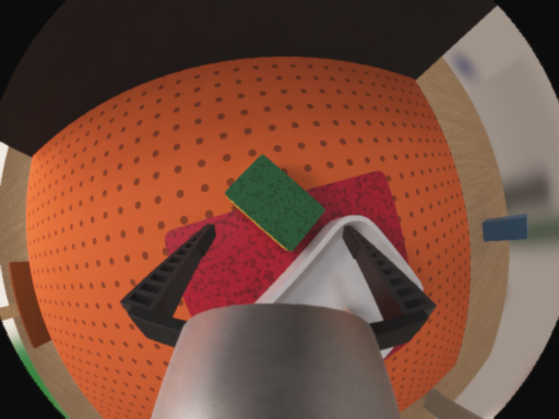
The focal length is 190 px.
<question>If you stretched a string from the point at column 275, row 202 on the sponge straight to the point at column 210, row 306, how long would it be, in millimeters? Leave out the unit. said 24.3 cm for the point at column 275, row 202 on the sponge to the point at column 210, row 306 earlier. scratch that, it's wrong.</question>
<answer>178</answer>
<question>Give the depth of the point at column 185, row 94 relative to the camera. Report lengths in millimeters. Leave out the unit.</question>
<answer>269</answer>
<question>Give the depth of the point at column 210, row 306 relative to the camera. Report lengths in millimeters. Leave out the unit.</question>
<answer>233</answer>
